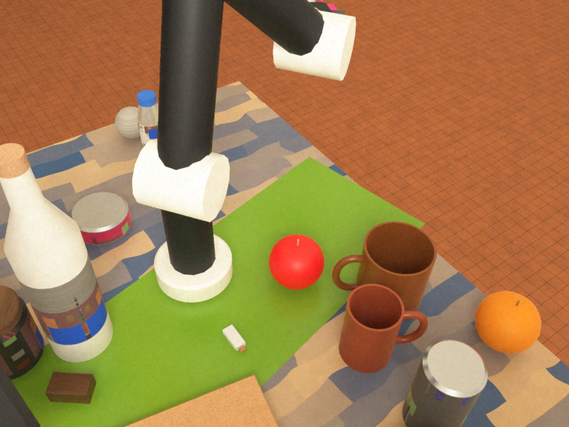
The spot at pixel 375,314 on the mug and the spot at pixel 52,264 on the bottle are 38.7 centimeters apart.
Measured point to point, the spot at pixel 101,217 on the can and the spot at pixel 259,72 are 201.5 centimeters apart.
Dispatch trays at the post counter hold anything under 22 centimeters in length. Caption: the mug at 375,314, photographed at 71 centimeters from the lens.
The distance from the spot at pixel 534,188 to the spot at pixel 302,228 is 163 centimeters.
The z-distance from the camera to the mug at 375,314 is 71 centimeters.
